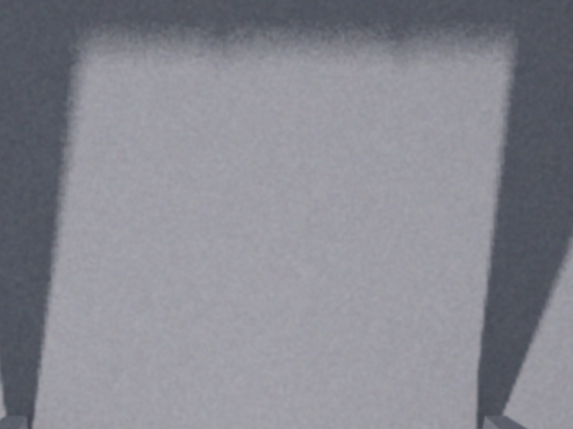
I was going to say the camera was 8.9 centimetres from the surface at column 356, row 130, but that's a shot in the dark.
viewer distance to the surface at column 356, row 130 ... 11.8 centimetres
